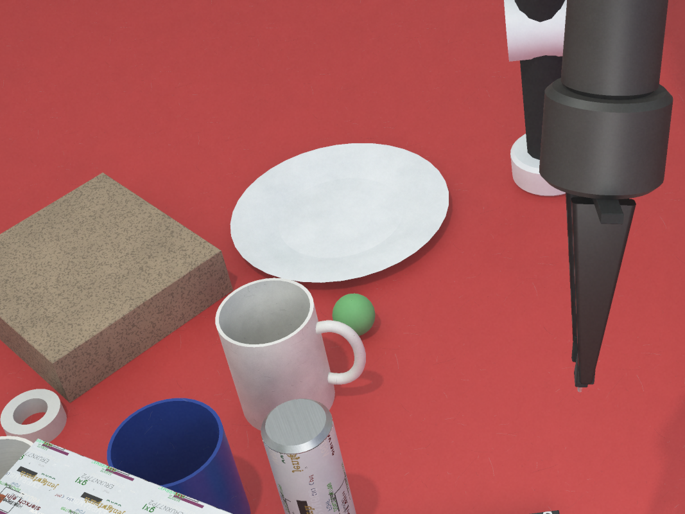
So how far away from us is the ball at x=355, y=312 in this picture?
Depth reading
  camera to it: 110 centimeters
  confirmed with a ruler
110 centimeters.
